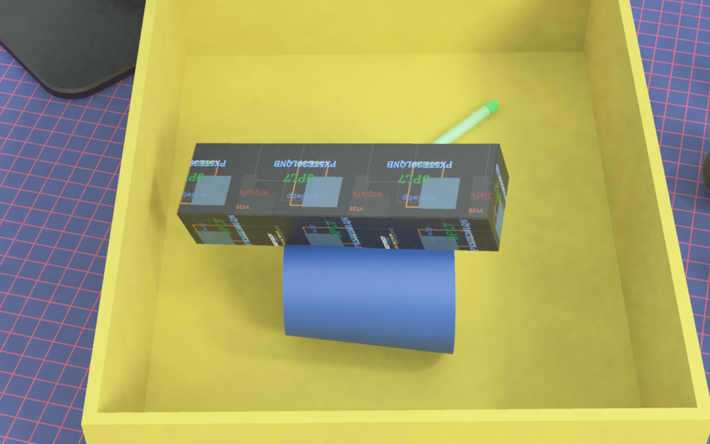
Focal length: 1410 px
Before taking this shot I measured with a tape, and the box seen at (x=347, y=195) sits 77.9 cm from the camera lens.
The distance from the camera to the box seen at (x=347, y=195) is 77.9 cm.
